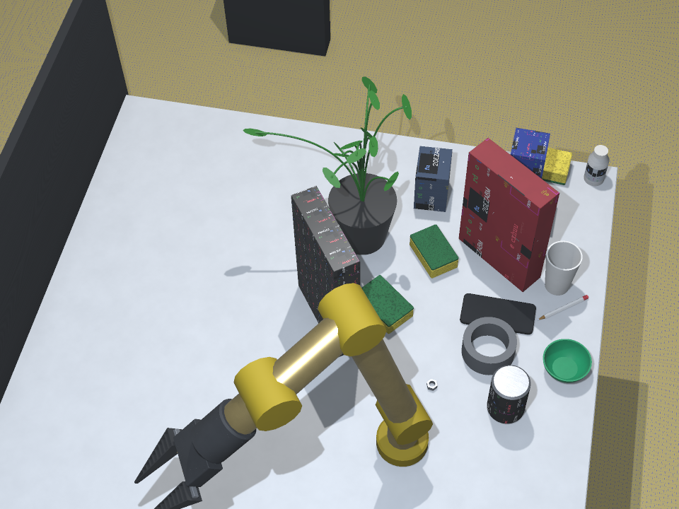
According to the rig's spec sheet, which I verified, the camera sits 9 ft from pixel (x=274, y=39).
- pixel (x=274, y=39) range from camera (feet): 9
